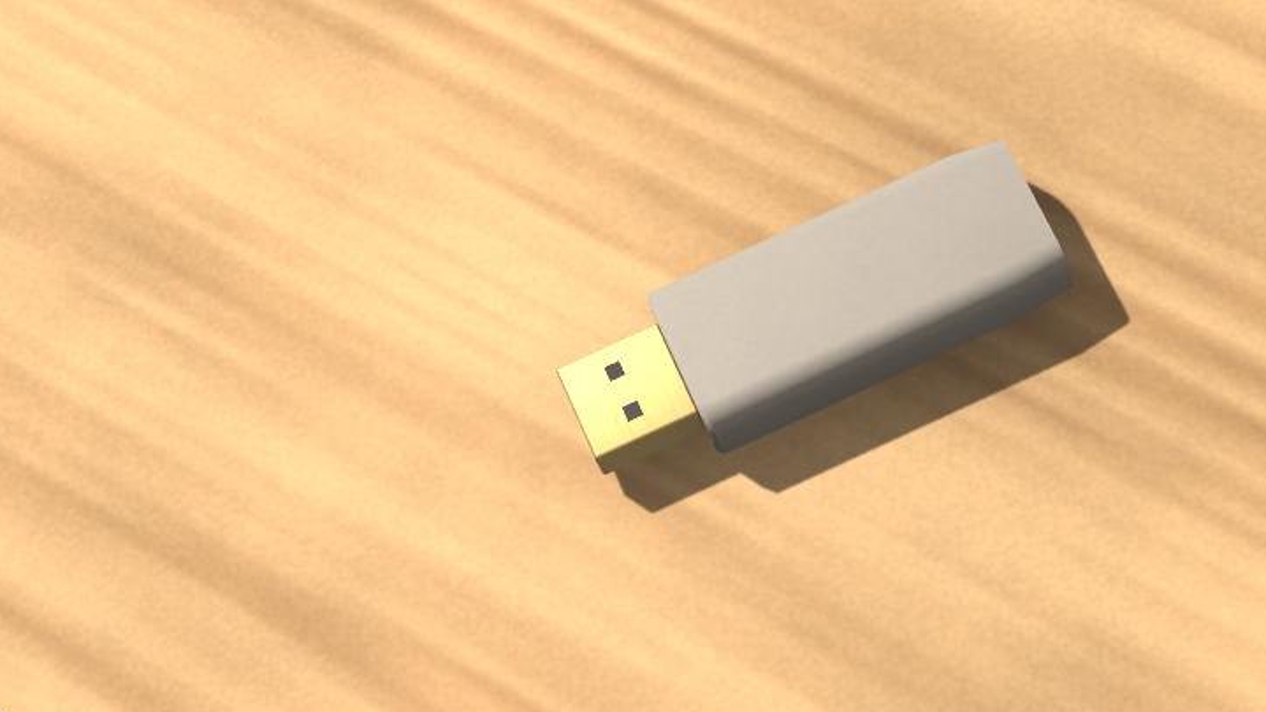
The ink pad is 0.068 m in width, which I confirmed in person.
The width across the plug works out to 0.019 m.
